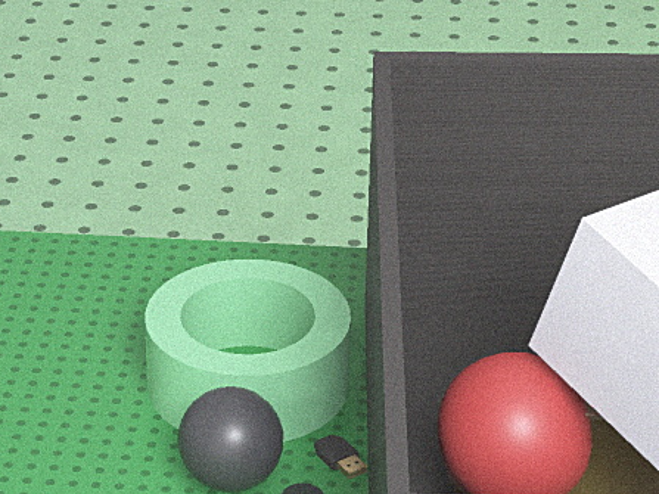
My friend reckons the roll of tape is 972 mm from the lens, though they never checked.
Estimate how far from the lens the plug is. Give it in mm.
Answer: 1176 mm
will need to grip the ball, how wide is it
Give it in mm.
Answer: 54 mm
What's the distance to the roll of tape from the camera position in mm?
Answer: 1264 mm
